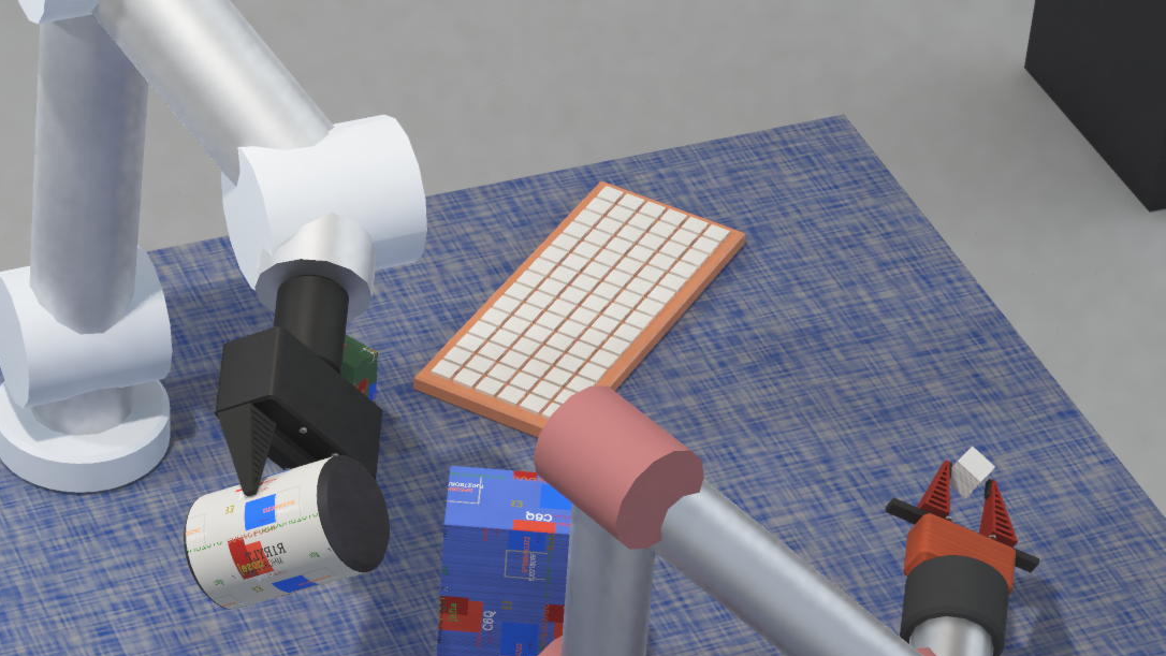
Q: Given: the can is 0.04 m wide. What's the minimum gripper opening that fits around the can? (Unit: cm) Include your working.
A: Real span ≈ 4.0 cm (as stated)
There's nothing to calculate: the width is 4.0 cm.
